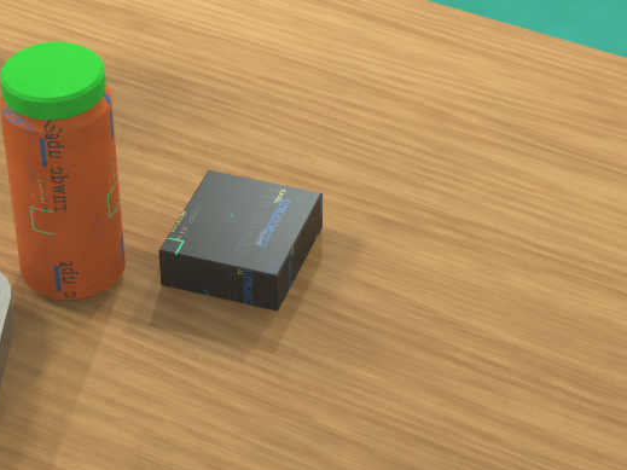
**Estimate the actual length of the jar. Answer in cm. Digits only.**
15

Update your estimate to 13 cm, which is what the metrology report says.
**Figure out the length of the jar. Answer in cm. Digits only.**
13

